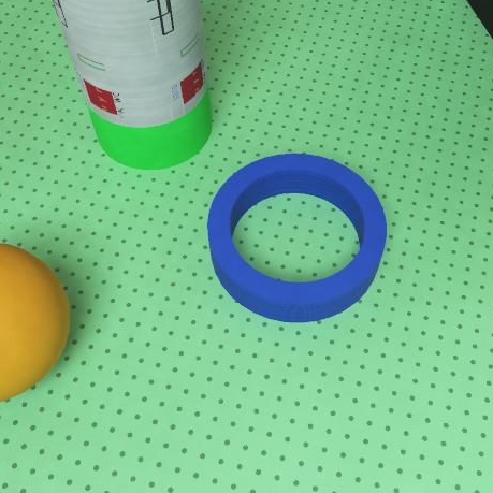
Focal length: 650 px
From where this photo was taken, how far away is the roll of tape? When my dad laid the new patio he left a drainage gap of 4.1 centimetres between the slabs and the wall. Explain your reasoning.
Real size: about 9.8 cm
Edge pixels: (208, 238), (386, 238)
Size in pixels = 386 - 208 = 178 px
Distance = focal length * real size / size in pixels = 650 * 9.8 / 178 = 35.8 cm
